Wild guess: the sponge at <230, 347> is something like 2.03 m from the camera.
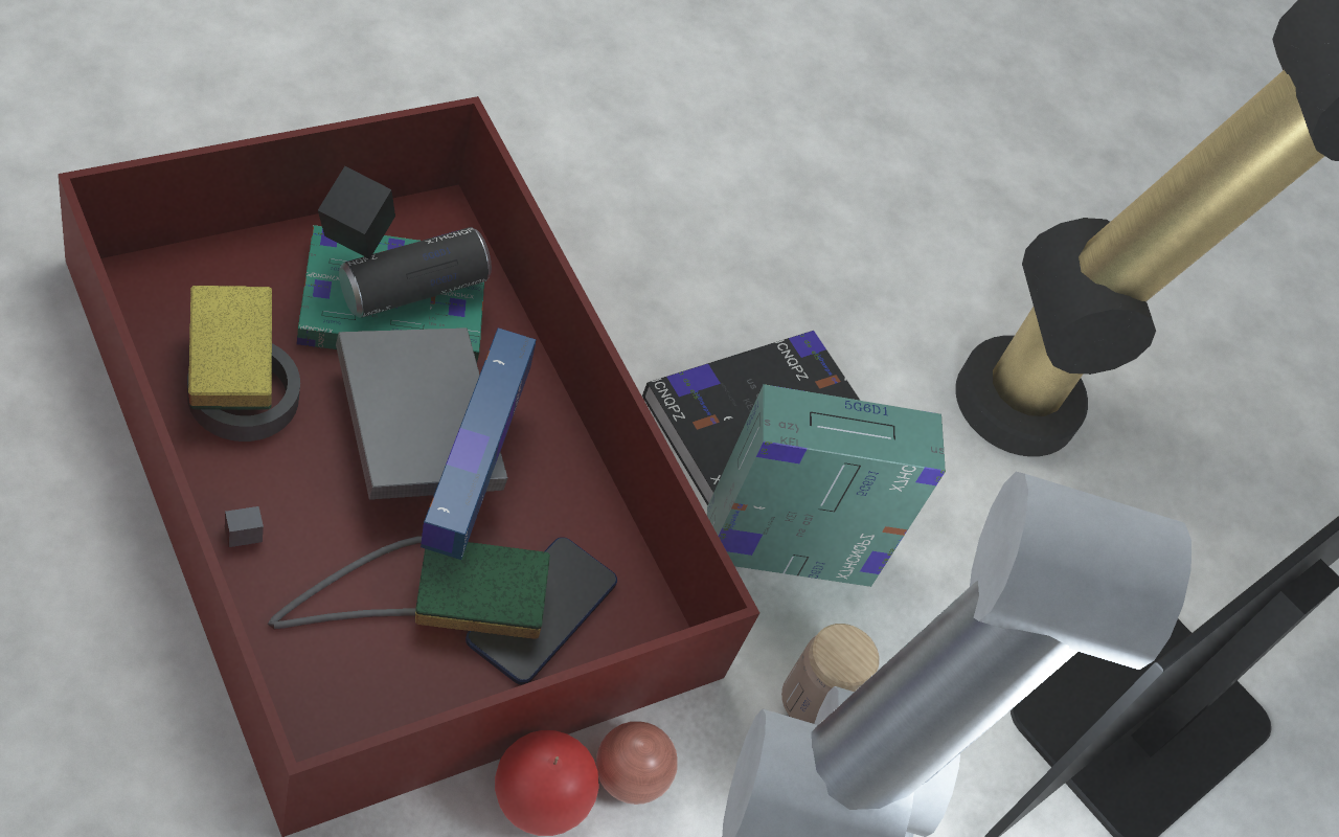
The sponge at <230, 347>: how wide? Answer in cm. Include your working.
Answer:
Distance ≈ 151.8 cm
Opposite edges: (189, 347), (271, 347)
Size in the image = 271 - 189 = 82 px
Focal length ≈ 1740 px
True size = distance * size in the image / focal length = 151.8 * 82 / 1740 = 7.2 cm
